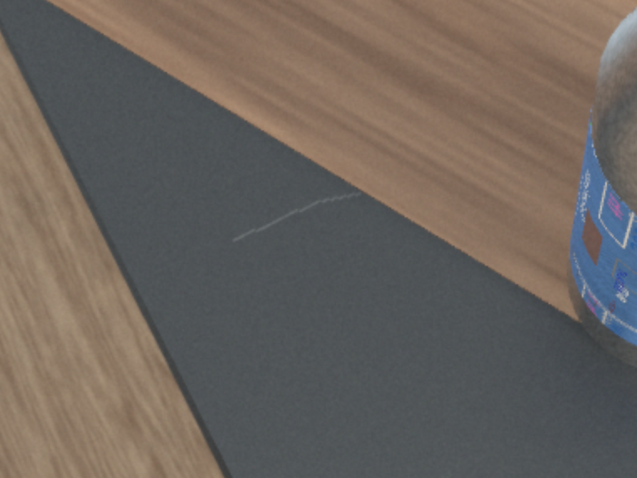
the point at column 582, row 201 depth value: 22.5cm
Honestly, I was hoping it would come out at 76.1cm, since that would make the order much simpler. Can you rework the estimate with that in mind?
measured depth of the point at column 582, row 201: 22.5cm
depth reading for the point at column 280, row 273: 28.5cm
